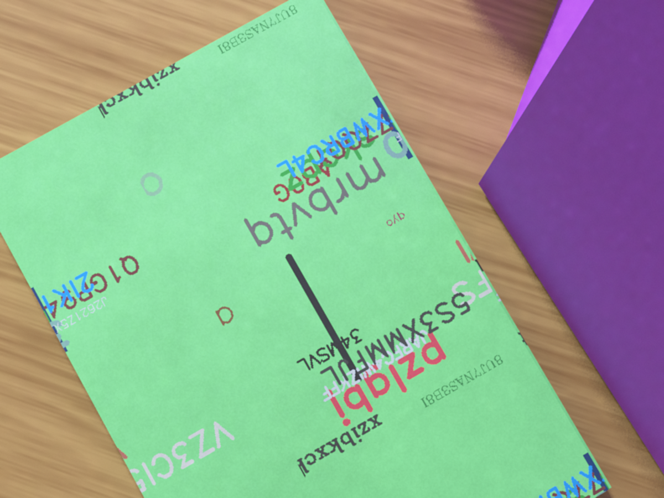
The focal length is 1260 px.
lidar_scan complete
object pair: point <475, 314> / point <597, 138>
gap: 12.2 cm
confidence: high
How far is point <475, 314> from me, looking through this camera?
36.6 cm
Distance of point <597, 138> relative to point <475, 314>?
12.2 cm
